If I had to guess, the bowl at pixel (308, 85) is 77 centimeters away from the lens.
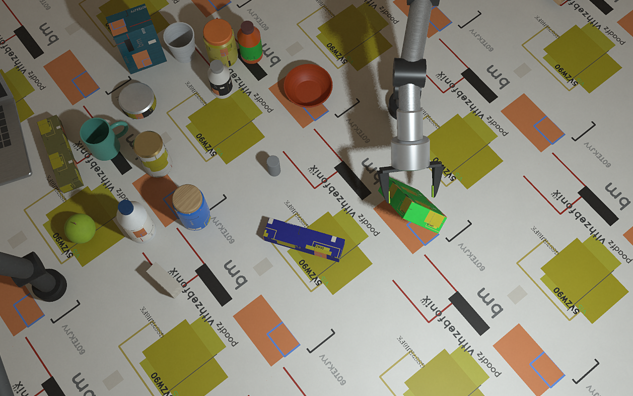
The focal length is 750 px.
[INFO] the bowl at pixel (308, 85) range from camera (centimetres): 182
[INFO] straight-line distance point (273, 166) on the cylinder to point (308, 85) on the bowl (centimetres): 25
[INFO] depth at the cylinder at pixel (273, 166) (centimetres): 169
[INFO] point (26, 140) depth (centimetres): 178
